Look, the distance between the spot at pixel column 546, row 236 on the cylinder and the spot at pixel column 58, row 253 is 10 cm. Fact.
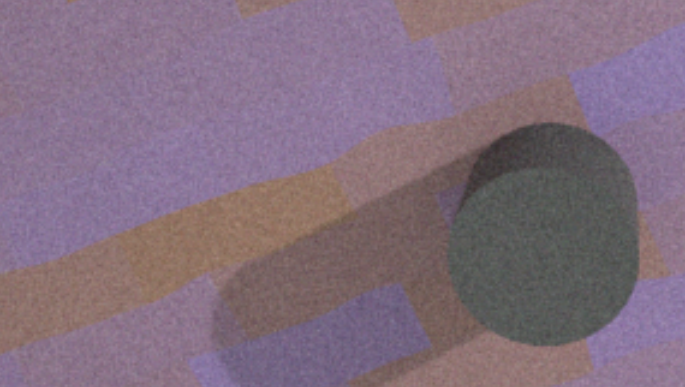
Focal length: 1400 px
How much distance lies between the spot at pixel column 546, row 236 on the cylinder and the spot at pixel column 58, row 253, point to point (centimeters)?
10
